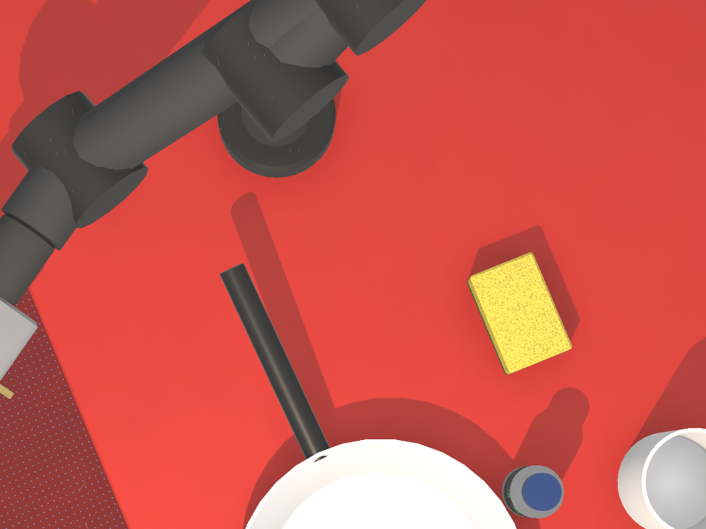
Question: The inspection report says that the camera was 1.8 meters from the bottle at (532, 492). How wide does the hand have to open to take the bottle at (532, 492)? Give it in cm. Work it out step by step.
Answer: Depth = 180.0 cm (your figure)
Edge pixels: (532, 466), (532, 517)
Span in the image = 517 − 466 = 51 px
Focal length ≈ 1710 px
Physical span = depth × span in the image / focal length = 180.0 × 51 / 1710 = 5.4 cm
